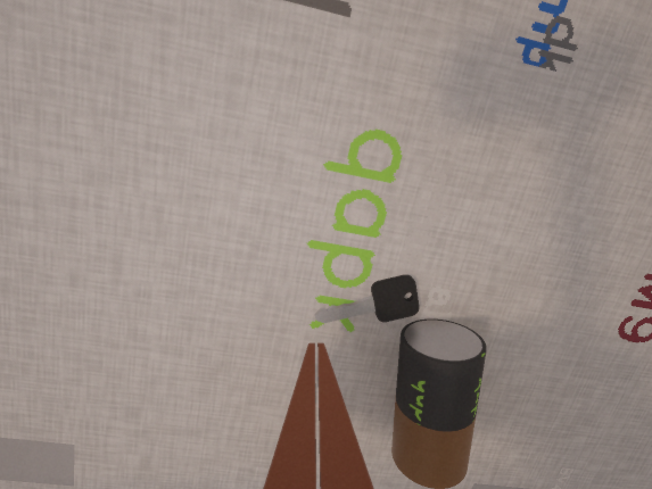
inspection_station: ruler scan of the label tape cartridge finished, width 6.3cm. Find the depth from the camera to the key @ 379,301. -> 16.3cm
